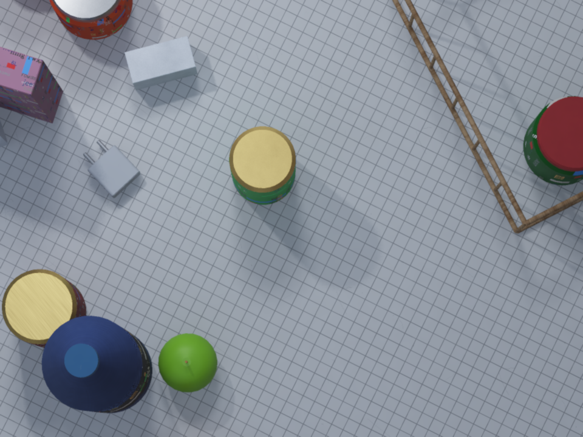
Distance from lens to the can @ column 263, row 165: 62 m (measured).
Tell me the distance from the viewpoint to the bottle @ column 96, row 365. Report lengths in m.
1.9 m
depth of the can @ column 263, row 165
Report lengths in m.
It looks closer to 2.11 m, so I'd double-check that 62 m.
